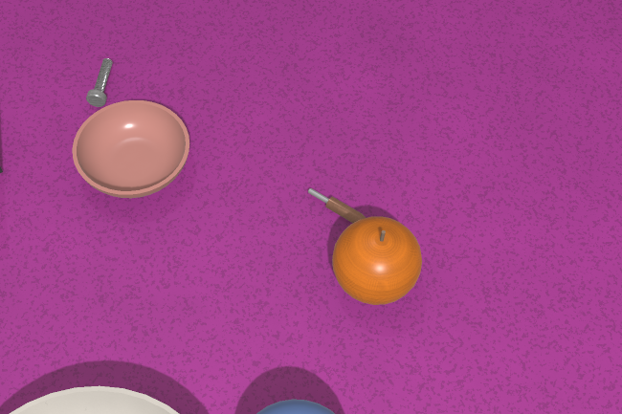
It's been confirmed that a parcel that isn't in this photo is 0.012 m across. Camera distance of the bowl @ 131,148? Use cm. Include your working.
Physical size: about 8.6 cm
Edge pixels: (73, 149), (188, 149)
Size in the image = 188 - 73 = 115 px
Focal length: about 820 px
Distance from the camera = focal length * physical size / size in the image = 820 * 8.6 / 115 = 61.3 cm
